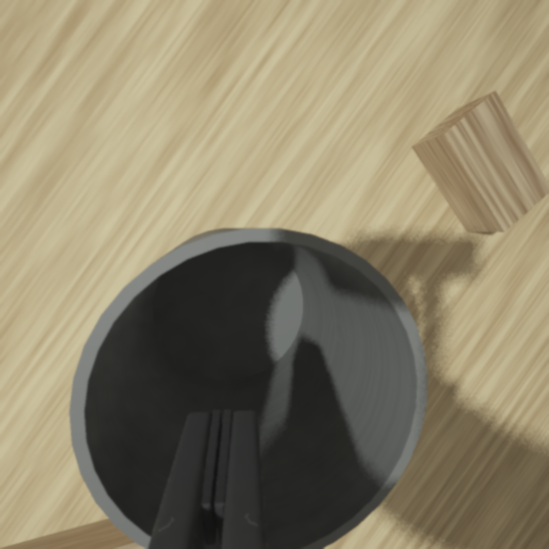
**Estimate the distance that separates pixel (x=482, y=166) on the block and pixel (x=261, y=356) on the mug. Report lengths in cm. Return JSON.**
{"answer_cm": 15.2}

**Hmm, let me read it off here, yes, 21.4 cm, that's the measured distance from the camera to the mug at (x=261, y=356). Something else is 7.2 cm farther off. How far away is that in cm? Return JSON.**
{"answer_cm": 28.6}

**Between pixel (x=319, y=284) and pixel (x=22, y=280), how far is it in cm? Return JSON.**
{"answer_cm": 15.3}

